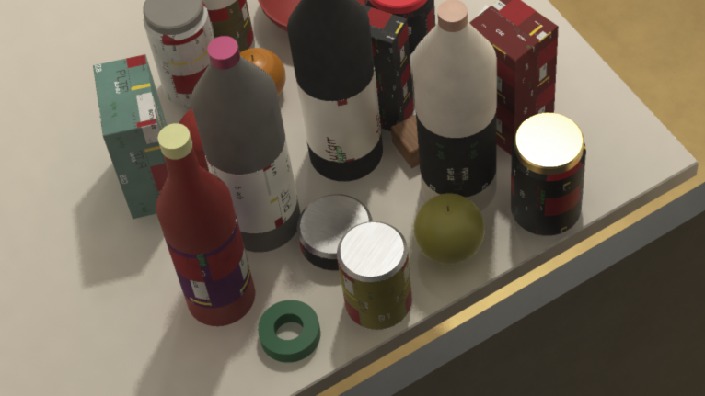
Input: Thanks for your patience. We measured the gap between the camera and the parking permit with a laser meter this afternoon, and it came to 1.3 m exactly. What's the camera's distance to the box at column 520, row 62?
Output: About 1.58 m.
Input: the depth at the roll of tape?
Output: About 1.57 m.
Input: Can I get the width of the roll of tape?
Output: About 0.06 m.
